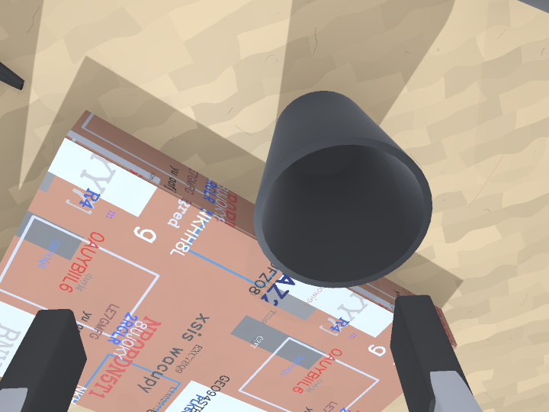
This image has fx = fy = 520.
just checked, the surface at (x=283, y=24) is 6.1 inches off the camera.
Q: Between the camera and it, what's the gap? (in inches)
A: 6.1 inches
